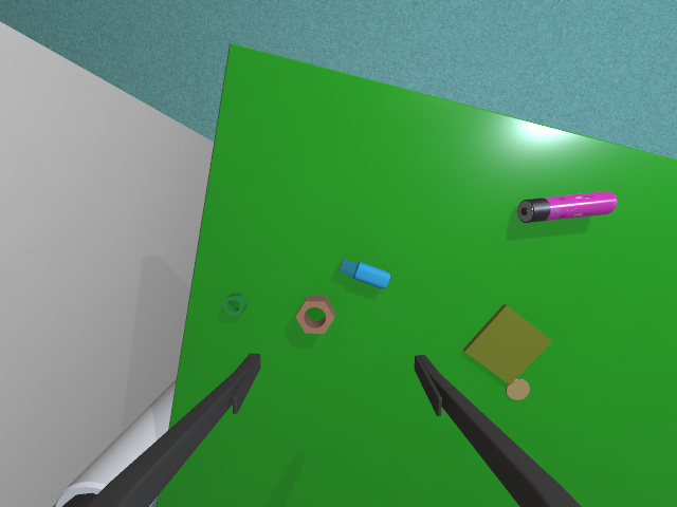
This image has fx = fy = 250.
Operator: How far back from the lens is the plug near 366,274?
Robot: 9.2 inches
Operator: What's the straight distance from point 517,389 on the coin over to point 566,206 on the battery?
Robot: 7.4 inches
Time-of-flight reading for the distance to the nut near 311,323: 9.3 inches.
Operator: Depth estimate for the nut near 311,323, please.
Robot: 9.3 inches
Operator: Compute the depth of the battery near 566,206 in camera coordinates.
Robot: 8.1 inches
